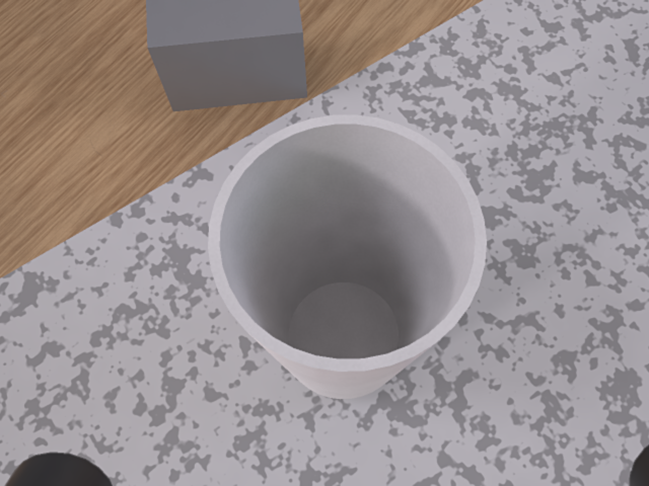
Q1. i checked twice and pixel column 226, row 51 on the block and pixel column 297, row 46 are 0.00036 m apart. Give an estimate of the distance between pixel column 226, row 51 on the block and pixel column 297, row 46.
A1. I think there's been a mix-up: it looks like 0.03 m, not 0.00036 m.

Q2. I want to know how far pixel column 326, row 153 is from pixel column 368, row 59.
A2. 0.146 m

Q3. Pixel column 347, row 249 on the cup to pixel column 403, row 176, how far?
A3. 0.059 m

